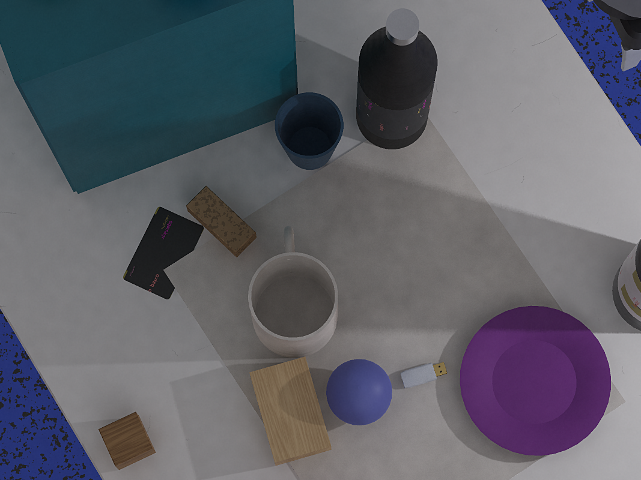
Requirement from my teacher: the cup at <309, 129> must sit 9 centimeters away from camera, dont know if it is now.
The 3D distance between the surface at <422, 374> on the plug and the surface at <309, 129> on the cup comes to 29 centimeters.
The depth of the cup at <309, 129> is 207 centimeters.
